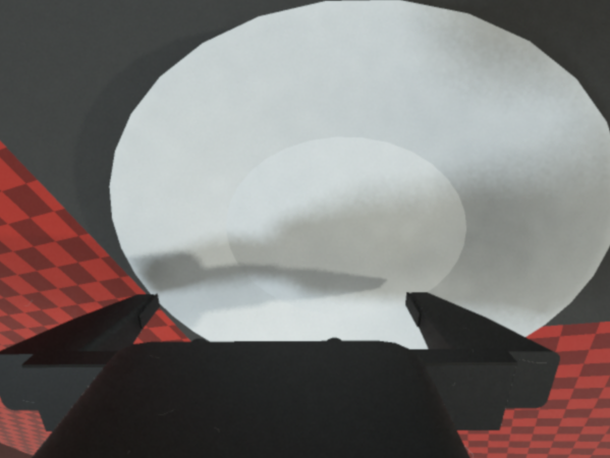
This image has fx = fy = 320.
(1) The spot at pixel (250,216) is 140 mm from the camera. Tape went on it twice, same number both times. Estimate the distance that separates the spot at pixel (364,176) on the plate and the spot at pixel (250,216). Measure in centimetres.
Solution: 5.2 cm
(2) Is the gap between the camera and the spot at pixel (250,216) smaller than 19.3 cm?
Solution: yes
